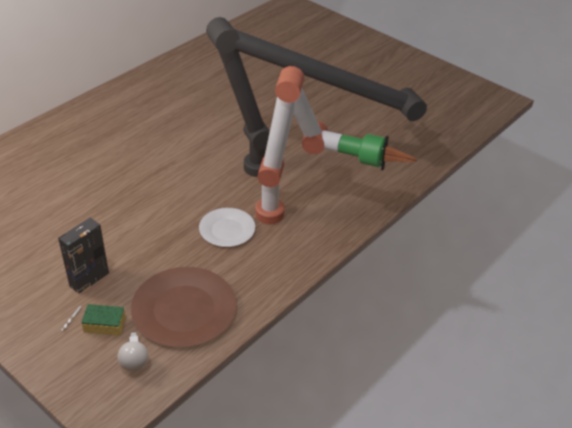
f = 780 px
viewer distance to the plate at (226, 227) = 2.1 metres.
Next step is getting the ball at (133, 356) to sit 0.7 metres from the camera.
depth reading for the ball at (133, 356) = 1.7 metres.
